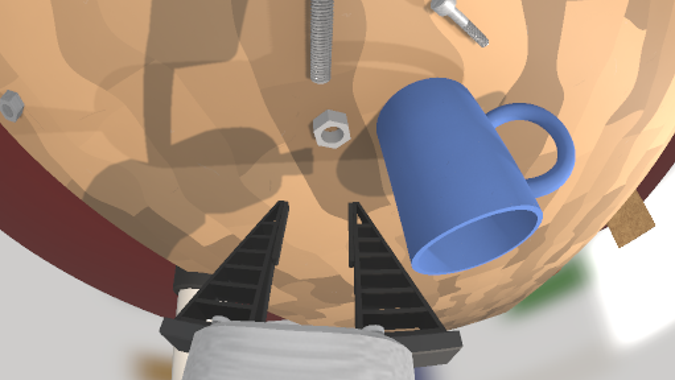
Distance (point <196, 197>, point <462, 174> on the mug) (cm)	19
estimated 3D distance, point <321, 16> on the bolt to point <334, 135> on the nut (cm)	7.7
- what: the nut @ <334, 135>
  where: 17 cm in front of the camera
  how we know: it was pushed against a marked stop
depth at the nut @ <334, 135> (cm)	17
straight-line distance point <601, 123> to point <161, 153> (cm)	36.2
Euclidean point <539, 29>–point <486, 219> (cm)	11.6
